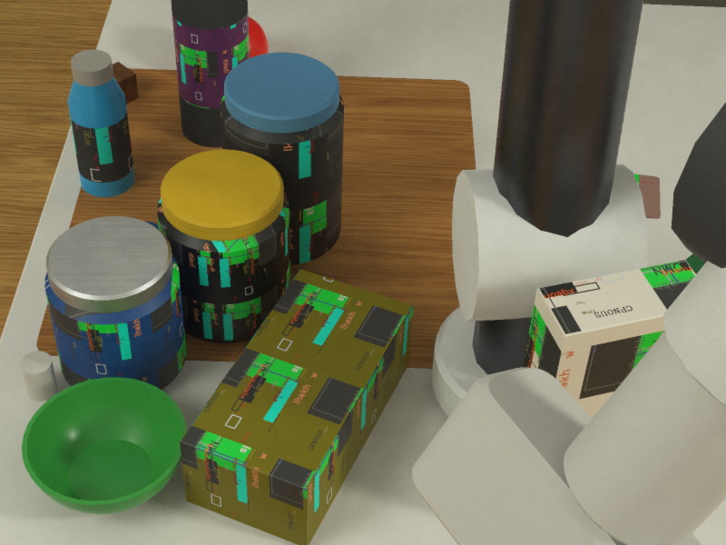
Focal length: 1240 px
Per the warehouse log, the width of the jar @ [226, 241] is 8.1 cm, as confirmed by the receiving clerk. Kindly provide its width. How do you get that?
True size = 8.1 cm (your figure)
So the width is 8.1 cm.
